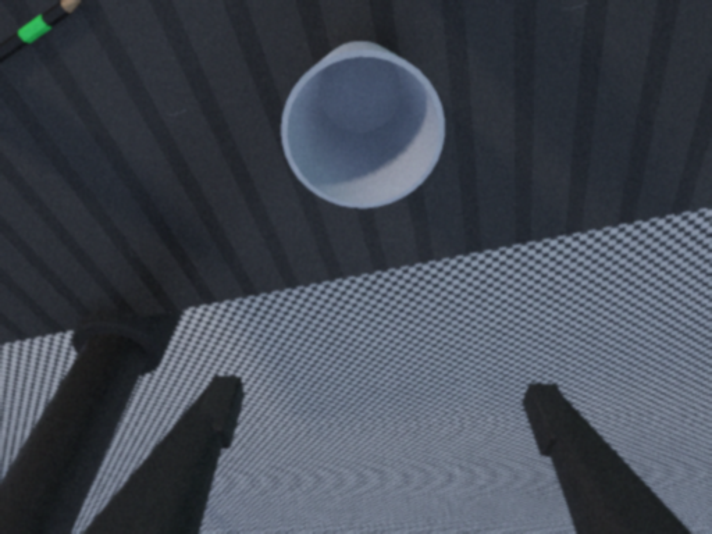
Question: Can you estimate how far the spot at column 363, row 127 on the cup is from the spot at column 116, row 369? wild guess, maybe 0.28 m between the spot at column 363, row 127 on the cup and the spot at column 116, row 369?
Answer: 0.32 m

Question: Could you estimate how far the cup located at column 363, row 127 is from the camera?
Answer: 0.31 m

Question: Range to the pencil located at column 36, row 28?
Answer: 0.264 m

